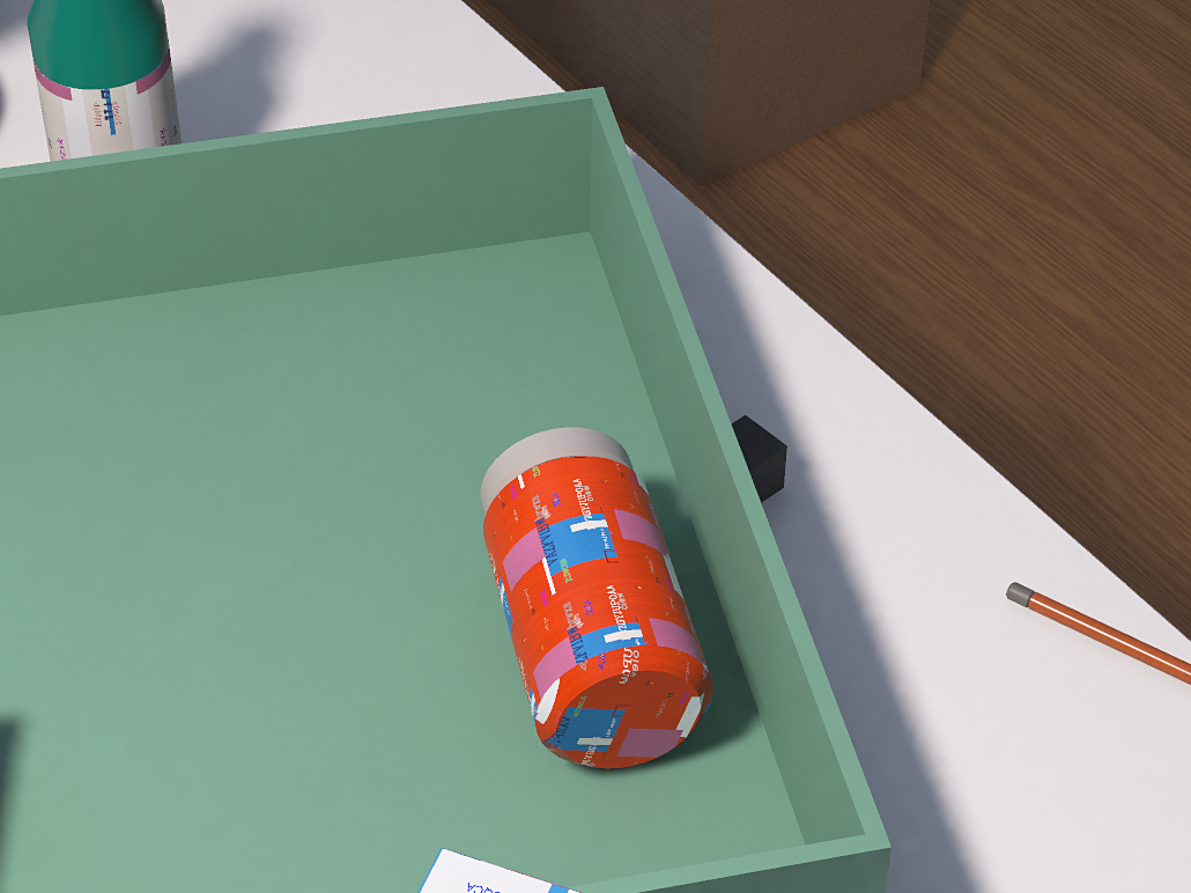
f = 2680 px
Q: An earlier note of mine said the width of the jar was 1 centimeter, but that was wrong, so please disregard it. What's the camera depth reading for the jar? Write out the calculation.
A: Real size: about 6.2 cm
Edges: (506, 621), (676, 574)
Size in the image = sqrt((676 - 506)^2 + (621 - 574)^2) = 176 px
Distance = focal length * real size / size in the image = 2680 * 6.2 / 176 = 94.4 cm
